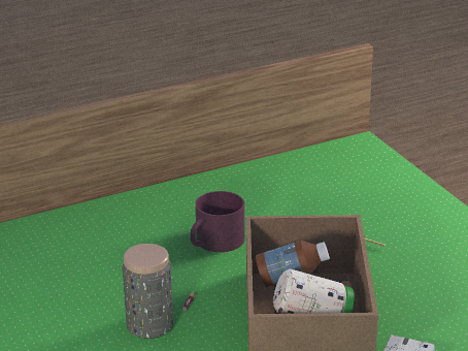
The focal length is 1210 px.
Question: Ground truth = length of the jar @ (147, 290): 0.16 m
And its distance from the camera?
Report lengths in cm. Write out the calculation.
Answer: Real span = 16.0 cm (given)
Endpoints: (145, 243), (150, 337)
Span in the image = √((150 - 145)² + (337 - 243)²) = 94 px
Depth = focal length · real span / span in the image = 1210 · 16.0 / 94 = 206.0 cm
